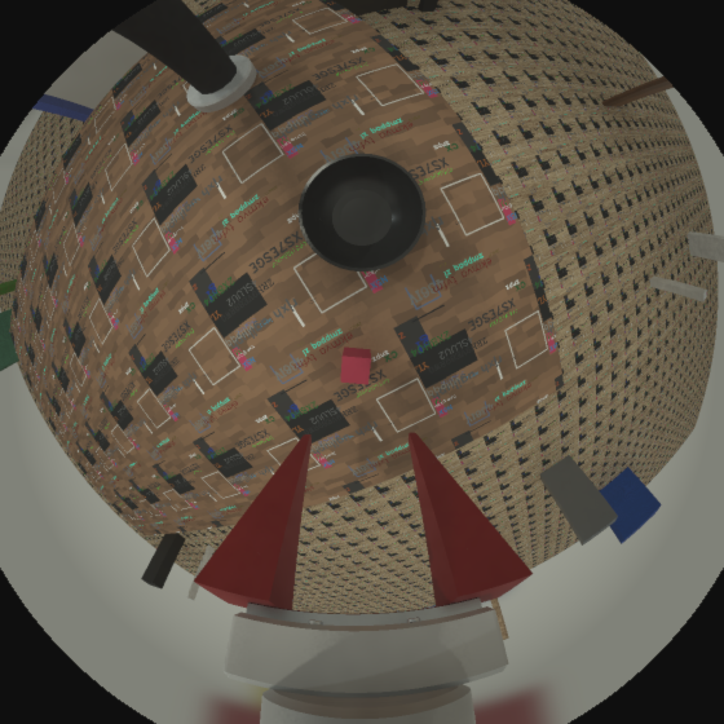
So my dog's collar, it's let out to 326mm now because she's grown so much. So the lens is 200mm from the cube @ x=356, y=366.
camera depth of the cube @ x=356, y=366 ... 200mm
